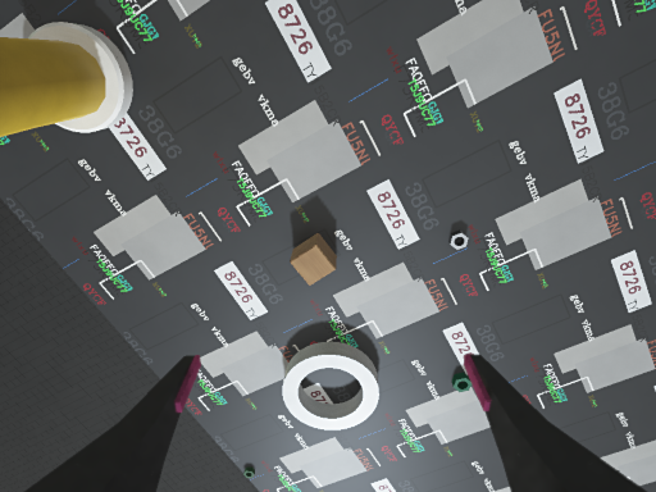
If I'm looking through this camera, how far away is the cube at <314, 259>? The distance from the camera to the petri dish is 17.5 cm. roughly 41.3 cm
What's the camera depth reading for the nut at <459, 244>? roughly 43.2 cm
